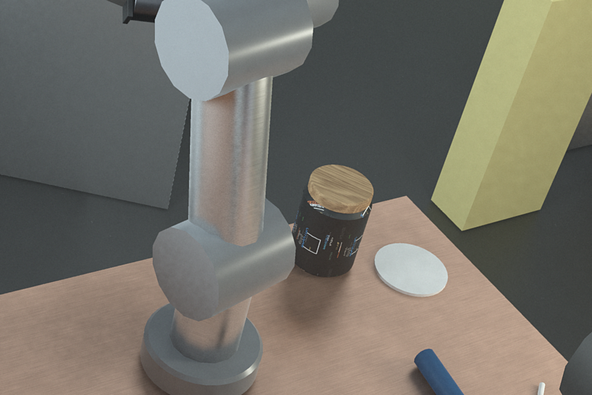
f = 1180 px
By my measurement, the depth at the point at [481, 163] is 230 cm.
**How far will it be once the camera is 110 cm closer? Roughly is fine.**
120 cm

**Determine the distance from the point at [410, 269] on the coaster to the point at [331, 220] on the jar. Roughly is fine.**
14 cm

